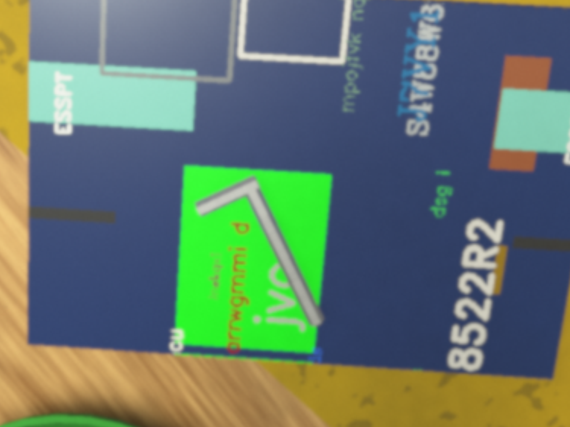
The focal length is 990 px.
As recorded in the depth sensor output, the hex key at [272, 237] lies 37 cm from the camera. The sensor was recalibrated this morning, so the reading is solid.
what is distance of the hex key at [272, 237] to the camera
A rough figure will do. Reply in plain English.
Measured from the camera, the hex key at [272, 237] is 37 cm away.
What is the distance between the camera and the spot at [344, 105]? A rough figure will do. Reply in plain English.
The camera depth at the spot at [344, 105] is 36 cm.
